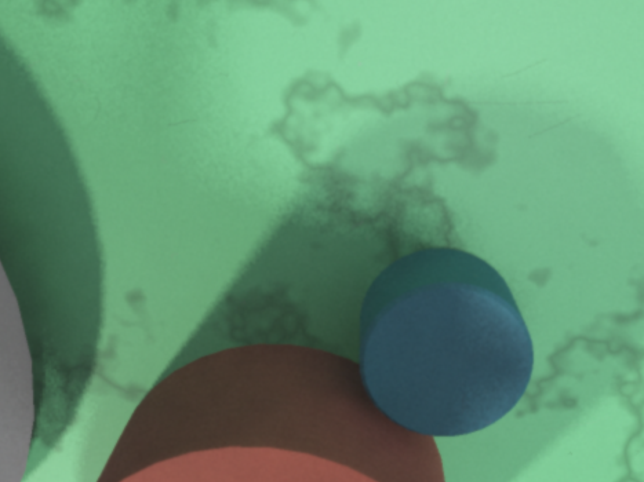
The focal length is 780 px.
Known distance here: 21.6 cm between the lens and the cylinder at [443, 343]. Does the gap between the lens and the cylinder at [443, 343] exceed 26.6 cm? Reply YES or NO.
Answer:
NO
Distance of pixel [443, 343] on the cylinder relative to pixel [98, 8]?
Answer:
13.3 cm
